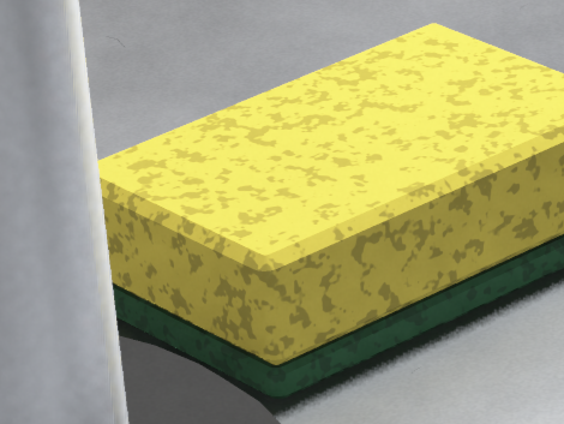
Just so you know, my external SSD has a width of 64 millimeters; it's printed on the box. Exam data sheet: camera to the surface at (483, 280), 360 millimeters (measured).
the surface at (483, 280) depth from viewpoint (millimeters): 360
